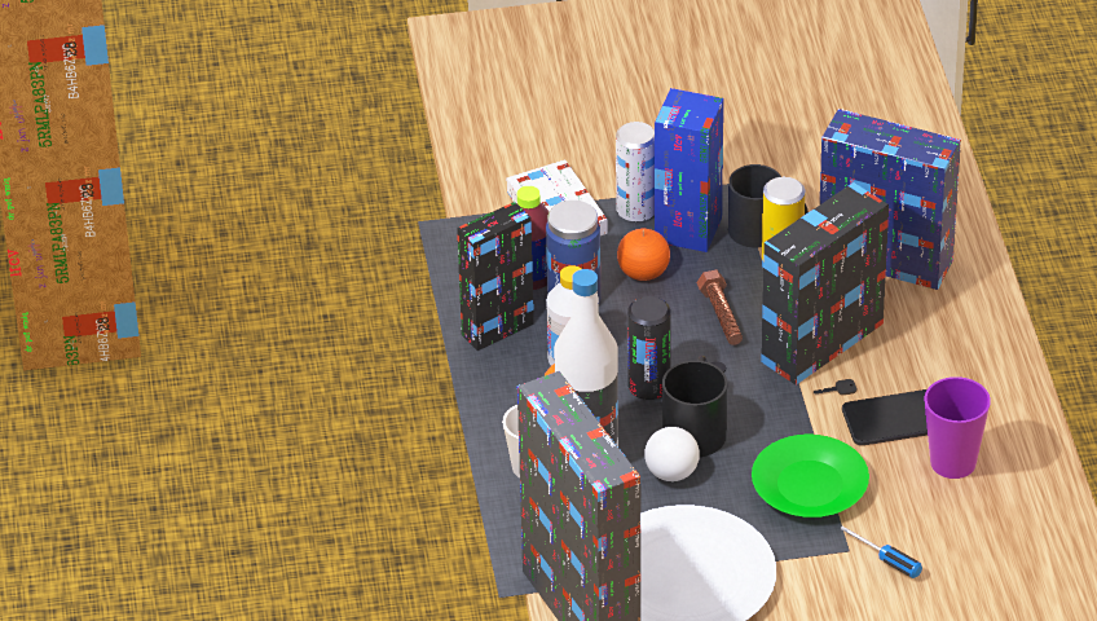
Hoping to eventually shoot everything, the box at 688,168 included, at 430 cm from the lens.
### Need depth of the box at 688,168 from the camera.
About 548 cm.

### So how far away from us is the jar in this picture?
Roughly 539 cm.

